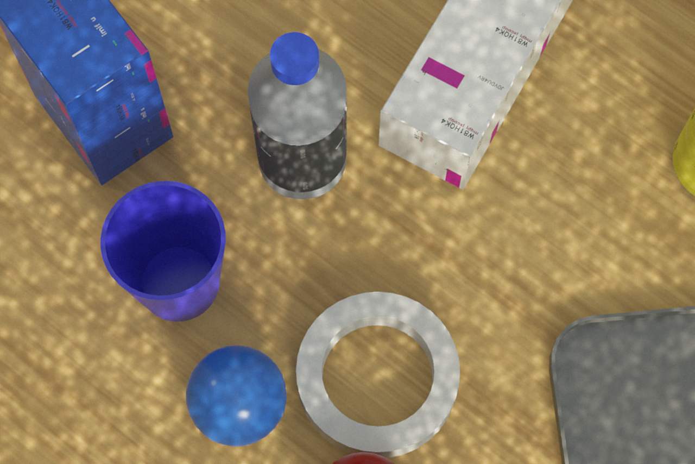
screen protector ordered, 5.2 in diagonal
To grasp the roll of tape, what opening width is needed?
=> Something like 4.3 in.
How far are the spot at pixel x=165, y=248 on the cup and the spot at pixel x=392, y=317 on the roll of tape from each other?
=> Approximately 6.6 in.
